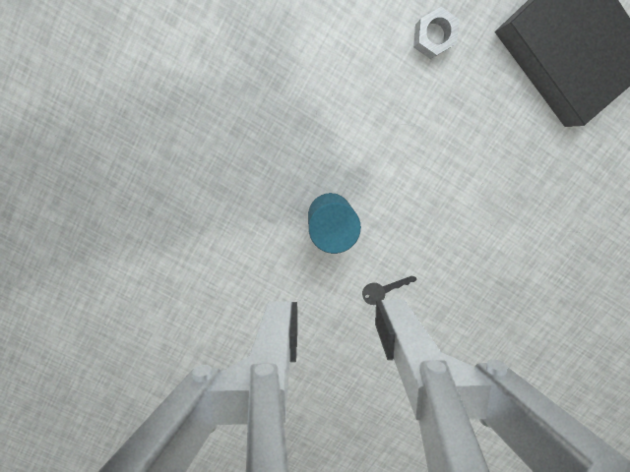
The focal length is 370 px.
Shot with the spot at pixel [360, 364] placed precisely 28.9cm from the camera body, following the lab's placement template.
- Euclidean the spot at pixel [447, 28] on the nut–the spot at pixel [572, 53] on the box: 7.4cm
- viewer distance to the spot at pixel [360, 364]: 28.9cm
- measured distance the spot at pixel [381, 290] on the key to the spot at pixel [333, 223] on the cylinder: 8.2cm
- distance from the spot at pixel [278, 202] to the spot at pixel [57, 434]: 26cm
